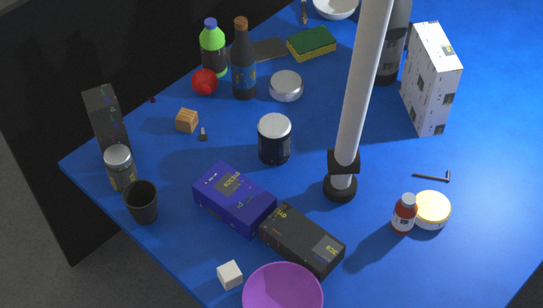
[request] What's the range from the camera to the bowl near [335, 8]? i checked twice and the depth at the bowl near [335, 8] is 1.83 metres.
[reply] 1.83 metres.
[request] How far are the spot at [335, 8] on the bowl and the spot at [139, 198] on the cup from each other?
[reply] 0.8 metres.
